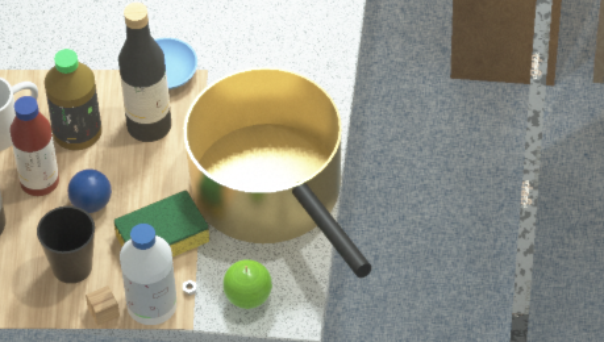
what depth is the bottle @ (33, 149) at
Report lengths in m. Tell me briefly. 3.2 m or so.
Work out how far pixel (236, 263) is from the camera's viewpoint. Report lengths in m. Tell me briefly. Roughly 3.15 m from the viewpoint.
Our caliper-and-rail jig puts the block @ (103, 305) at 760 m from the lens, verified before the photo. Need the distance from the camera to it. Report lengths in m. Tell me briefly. It looks closer to 3.14 m, so I'd double-check that 760 m.
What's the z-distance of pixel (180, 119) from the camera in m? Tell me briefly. It's about 3.35 m away.
